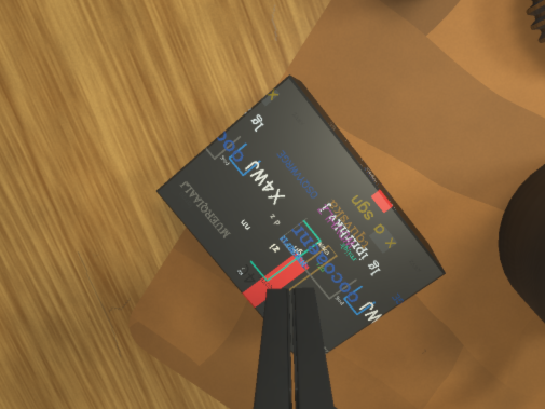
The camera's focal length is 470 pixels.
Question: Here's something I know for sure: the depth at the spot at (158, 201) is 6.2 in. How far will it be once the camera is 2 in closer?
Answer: 4.2 in

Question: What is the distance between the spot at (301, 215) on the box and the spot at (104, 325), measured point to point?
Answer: 3.7 in

